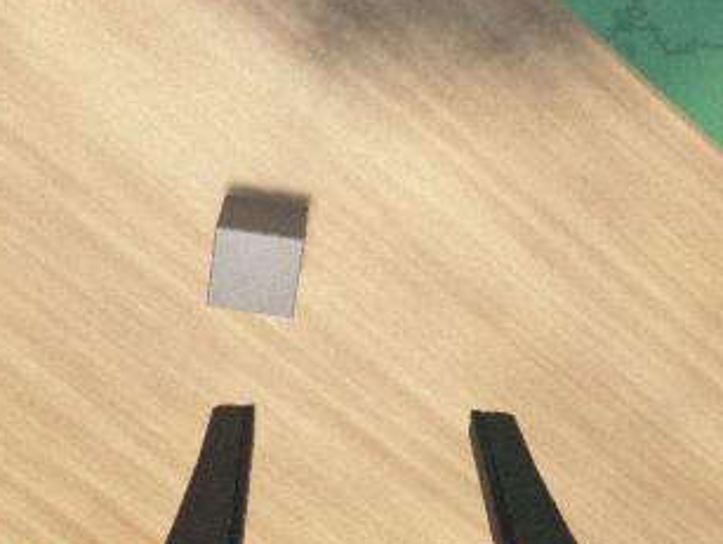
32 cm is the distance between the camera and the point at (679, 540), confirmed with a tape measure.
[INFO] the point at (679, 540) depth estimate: 32 cm
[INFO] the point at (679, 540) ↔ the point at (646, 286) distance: 9 cm
